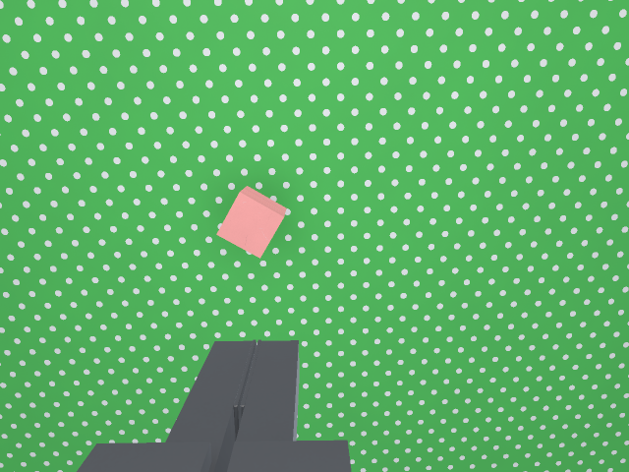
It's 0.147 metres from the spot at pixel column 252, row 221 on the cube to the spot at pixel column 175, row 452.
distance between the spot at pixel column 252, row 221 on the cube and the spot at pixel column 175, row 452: 0.147 metres
